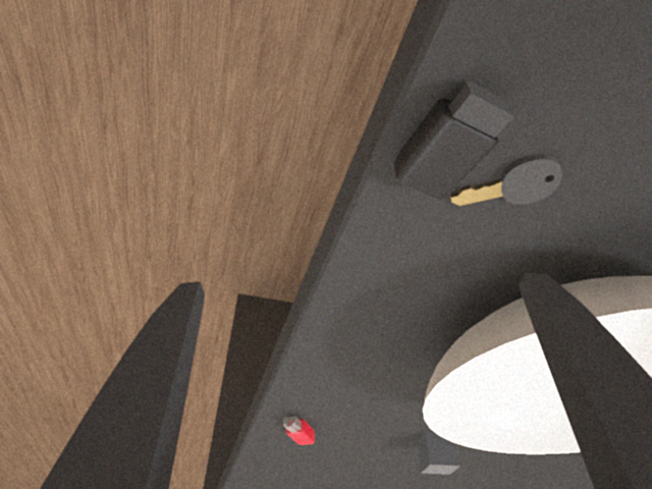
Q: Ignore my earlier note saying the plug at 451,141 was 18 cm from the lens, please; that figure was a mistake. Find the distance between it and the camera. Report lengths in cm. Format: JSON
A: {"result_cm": 14.6}
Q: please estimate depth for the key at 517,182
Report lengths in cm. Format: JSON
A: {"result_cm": 17.4}
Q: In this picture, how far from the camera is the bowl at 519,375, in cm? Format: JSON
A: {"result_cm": 30}
